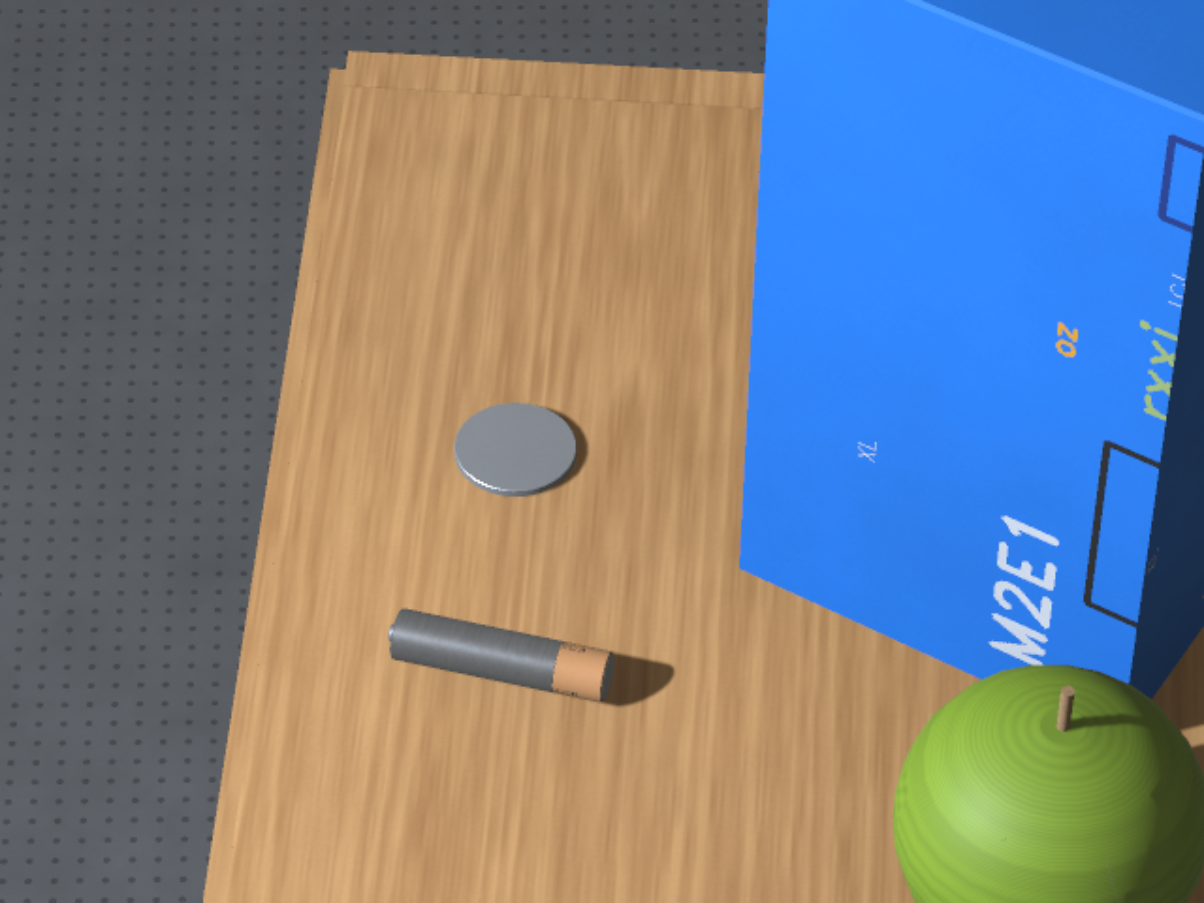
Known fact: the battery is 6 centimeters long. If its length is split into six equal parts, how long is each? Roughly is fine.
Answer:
1 centimeter.
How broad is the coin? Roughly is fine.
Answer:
3 centimeters.
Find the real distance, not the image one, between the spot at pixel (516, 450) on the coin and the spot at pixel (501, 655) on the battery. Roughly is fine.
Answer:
8 centimeters.
